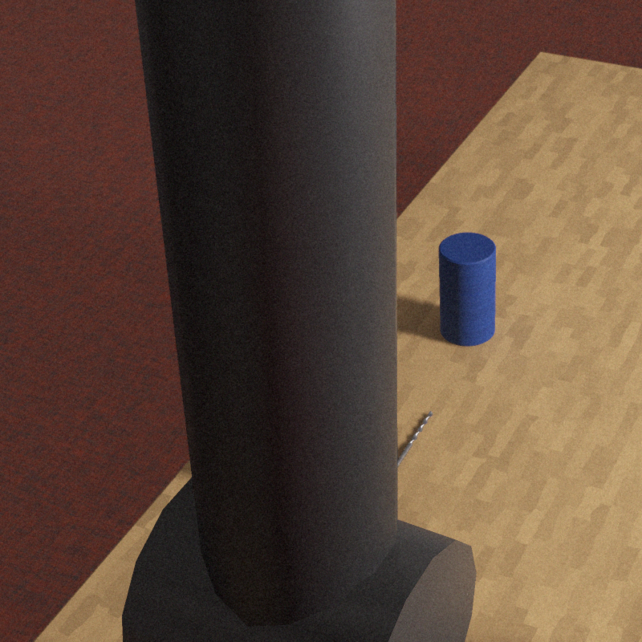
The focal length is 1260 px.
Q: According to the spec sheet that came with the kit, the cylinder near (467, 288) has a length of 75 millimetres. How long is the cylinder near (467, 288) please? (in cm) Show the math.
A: Actual size ≈ 7.5 cm (given)
No estimate is needed, so the answer is 7.5 cm.
